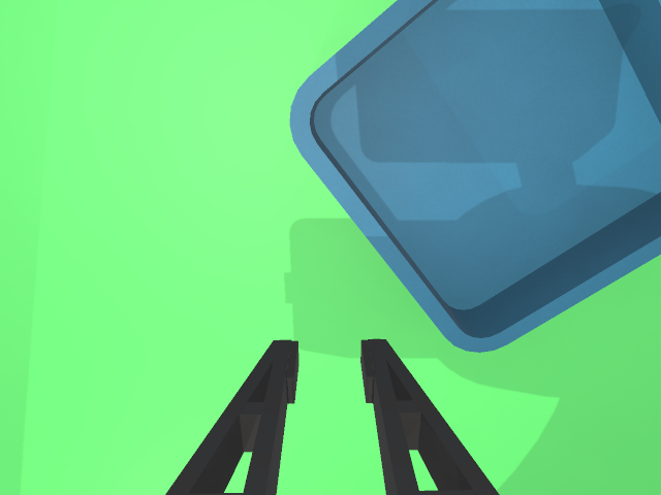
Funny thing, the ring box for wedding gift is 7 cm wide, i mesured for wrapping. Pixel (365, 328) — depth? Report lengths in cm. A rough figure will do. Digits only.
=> 15
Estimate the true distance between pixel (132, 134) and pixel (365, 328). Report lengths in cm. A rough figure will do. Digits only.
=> 10
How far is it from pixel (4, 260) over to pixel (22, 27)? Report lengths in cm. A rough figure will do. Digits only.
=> 8
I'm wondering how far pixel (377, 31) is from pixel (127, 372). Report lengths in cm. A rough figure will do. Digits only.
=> 15
